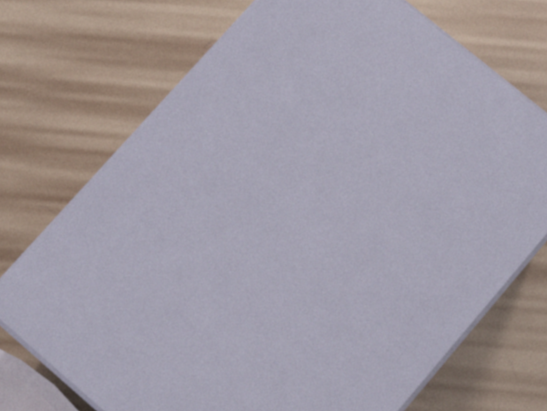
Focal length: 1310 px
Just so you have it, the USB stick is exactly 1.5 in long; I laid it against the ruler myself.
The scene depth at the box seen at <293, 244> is 8.4 in.
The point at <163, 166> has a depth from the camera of 8.6 in.
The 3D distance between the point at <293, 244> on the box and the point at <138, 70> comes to 3.6 in.
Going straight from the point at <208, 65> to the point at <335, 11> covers 0.9 in.
